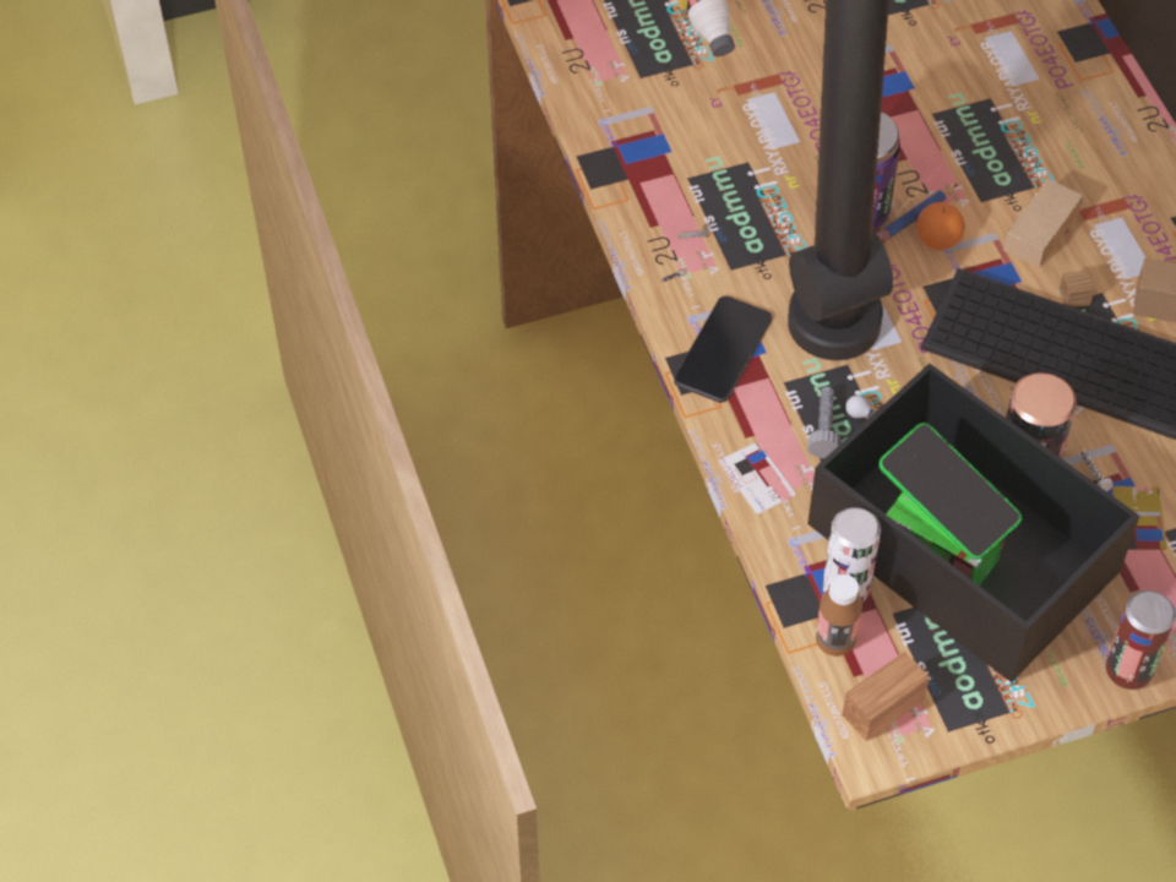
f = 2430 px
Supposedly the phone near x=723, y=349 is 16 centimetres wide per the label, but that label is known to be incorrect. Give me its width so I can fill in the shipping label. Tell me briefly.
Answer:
Around 7 centimetres, I'd say.
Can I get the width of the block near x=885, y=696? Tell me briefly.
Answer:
Approximately 6 centimetres.
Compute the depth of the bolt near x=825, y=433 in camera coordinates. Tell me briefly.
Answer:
About 285 centimetres.
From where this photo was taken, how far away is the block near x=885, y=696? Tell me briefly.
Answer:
263 centimetres from the camera.
